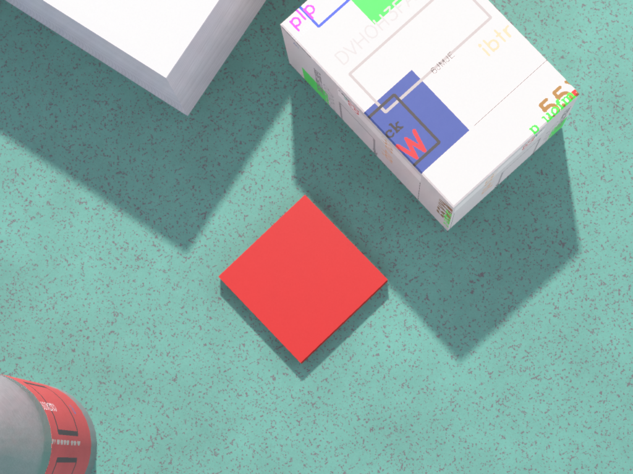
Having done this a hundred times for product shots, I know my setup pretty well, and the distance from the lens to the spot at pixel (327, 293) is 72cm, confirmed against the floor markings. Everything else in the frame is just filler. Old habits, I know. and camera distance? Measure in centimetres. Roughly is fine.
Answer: I'll go with the given 72cm.
